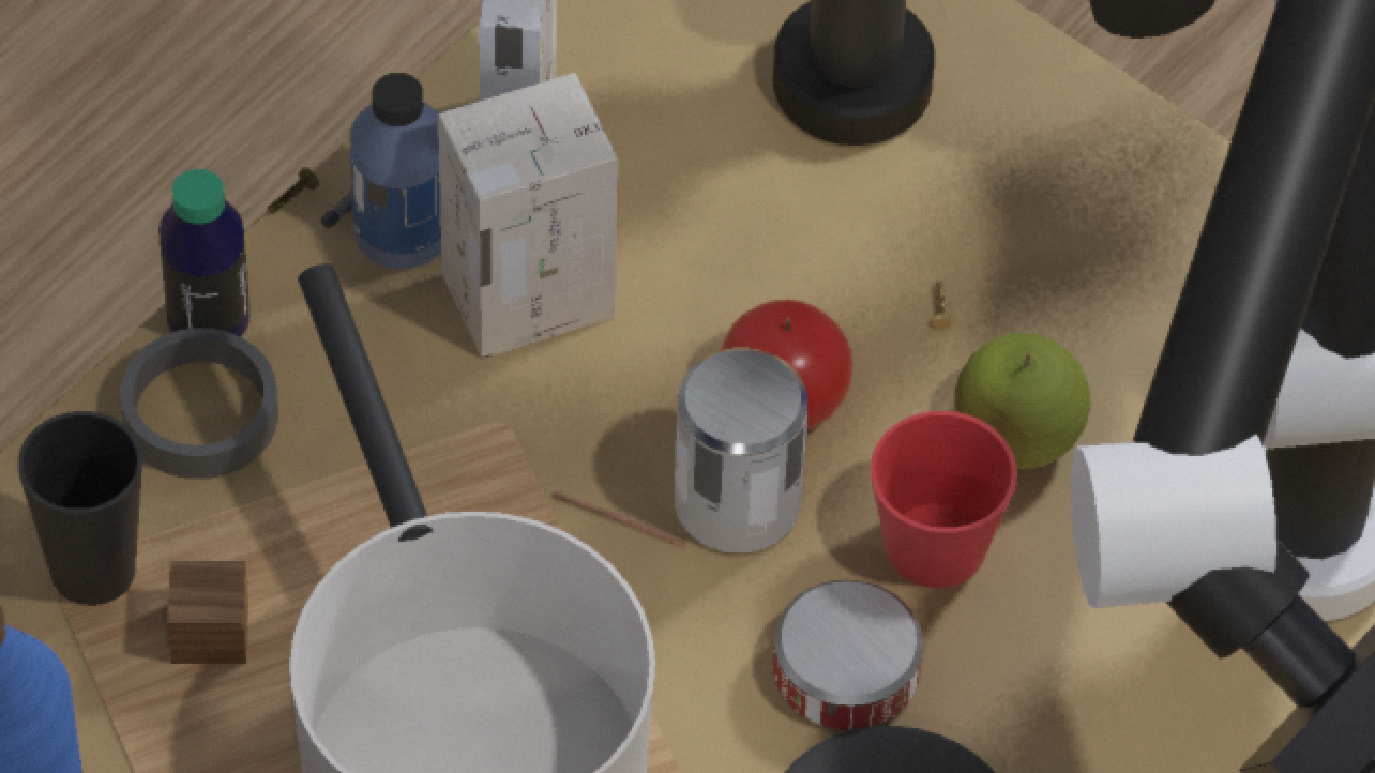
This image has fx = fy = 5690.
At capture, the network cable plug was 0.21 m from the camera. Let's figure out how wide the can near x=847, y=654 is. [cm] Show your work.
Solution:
Distance from the camera: about 323.1 cm
Endpoints: (774, 655), (922, 655)
Size in pixels = 922 - 774 = 148 px
True size = distance from the camera * size in pixels / focal length = 323.1 * 148 / 5690 = 8.4 cm
